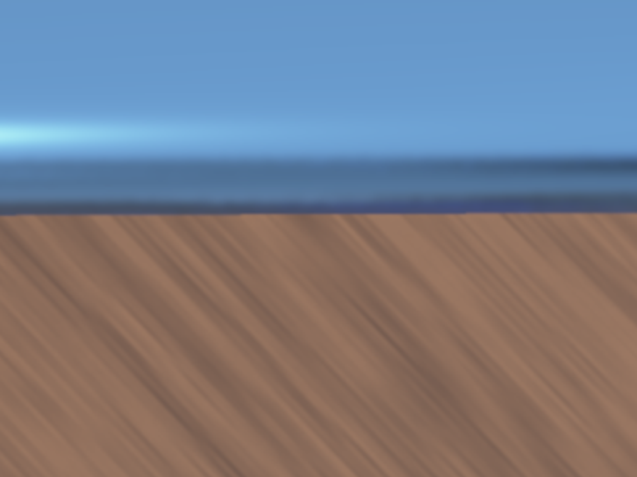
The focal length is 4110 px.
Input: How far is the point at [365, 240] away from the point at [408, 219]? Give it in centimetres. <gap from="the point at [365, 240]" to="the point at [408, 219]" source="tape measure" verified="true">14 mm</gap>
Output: It comes to 1.4 cm.
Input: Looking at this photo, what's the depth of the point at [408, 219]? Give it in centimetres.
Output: Depth: 117.2 cm.
